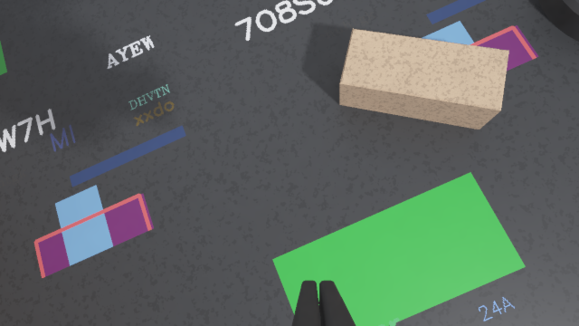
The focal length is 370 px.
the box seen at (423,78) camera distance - 20.6 cm.
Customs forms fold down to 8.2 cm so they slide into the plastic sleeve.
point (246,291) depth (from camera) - 22.5 cm.
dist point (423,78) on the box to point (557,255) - 12.5 cm.
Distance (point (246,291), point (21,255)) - 15.8 cm.
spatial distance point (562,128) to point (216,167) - 21.6 cm.
